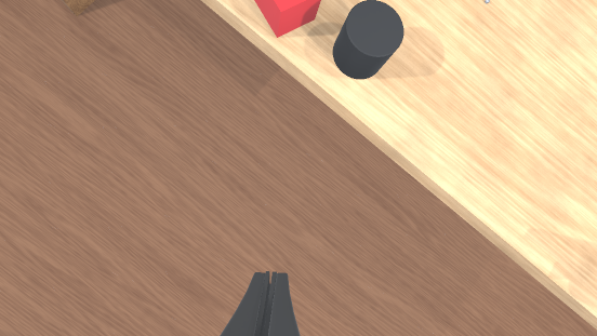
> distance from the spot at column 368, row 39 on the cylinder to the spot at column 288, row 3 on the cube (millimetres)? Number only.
75
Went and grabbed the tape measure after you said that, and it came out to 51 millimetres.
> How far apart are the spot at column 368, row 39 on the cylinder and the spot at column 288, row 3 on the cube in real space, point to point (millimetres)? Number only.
51
